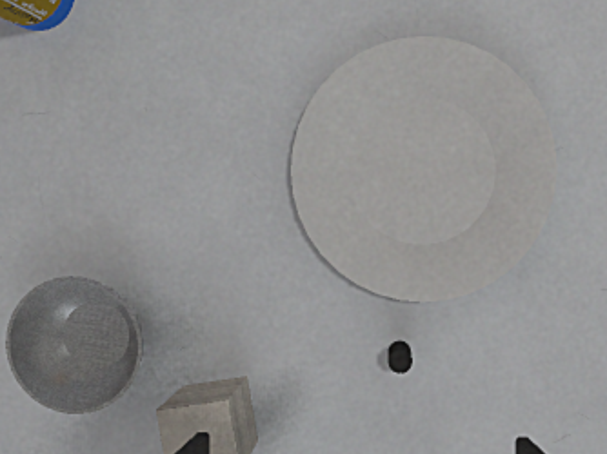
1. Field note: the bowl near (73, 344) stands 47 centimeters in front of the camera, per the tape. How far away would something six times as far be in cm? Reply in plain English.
That comes to 282 centimeters.
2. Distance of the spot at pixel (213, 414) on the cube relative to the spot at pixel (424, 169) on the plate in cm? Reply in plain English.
Between the spot at pixel (424, 169) on the plate and the spot at pixel (213, 414) on the cube, the distance is 23.8 centimeters.
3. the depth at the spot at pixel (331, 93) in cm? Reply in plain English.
The spot at pixel (331, 93) sits 41.7 centimeters from the camera.
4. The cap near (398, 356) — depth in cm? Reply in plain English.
Measured from the camera, the cap near (398, 356) is 40.7 centimeters away.
